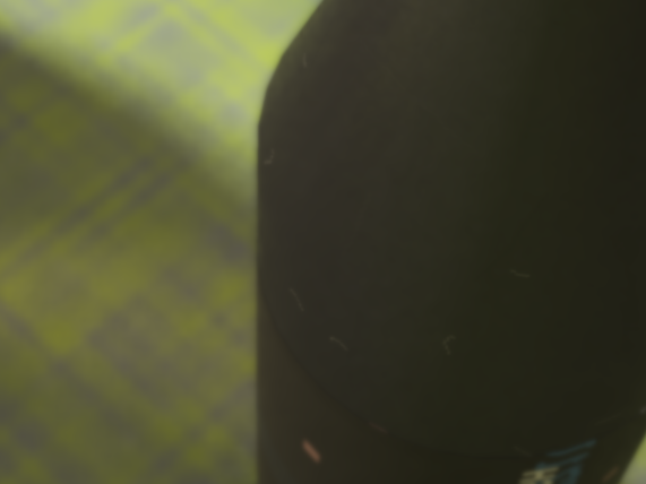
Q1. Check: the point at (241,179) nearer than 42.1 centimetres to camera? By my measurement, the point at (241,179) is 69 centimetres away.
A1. Nope.

